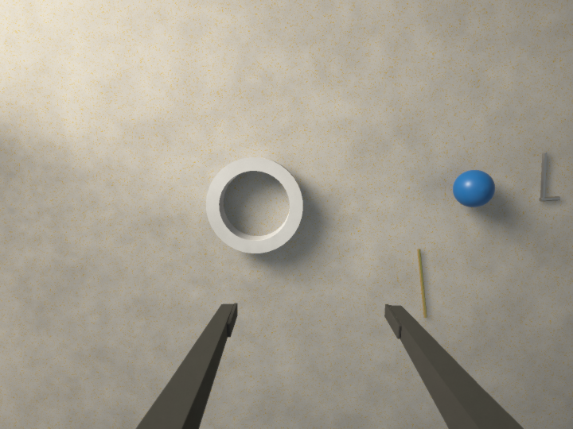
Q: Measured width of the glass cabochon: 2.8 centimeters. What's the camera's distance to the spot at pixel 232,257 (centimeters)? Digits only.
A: 41.4
